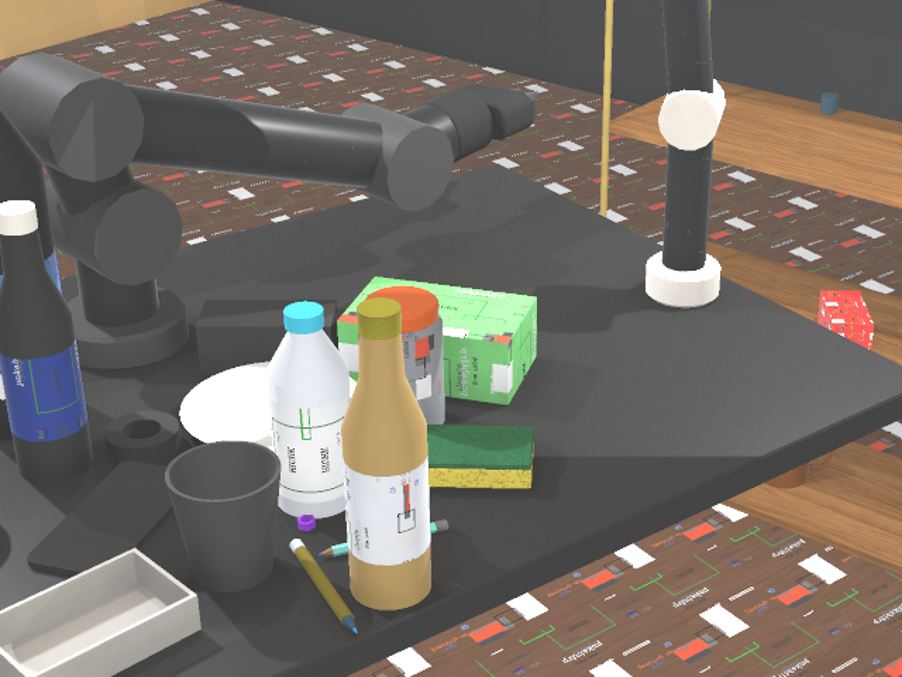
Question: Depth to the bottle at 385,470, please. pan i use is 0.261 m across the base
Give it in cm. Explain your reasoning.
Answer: True size ≈ 5.9 cm
Edges: (343, 456), (428, 452)
Size in pixels = √((428 - 343)² + (456 - 452)²) = 85 px
Focal length ≈ 1550 px
Distance from the camera = focal length · true size / size in pixels = 1550 · 5.9 / 85 = 107.6 cm
